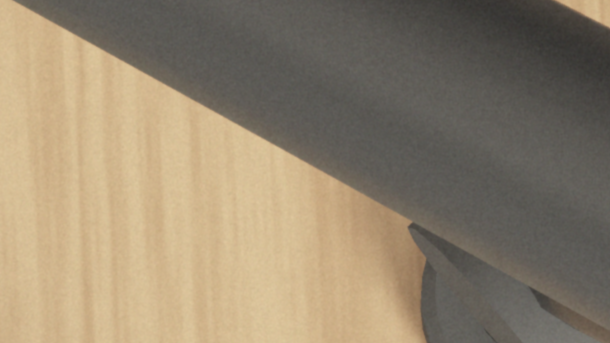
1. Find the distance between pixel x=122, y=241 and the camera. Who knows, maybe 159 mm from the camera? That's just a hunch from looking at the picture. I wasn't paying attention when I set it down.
1105 mm
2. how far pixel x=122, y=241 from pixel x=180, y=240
17 mm
